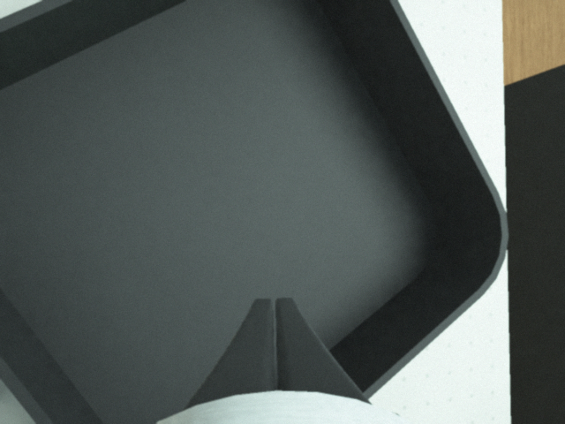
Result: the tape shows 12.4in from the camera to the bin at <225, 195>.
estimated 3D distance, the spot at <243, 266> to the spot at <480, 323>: 8.5in
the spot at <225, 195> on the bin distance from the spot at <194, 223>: 1.1in
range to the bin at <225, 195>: 12.4in
